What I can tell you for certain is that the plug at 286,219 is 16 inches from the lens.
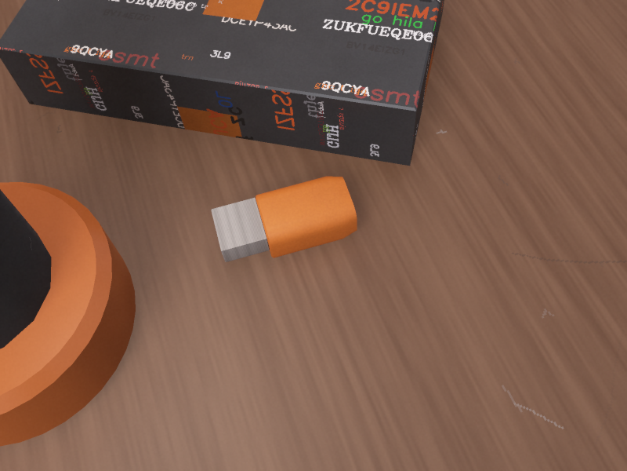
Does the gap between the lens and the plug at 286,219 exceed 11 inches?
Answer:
yes
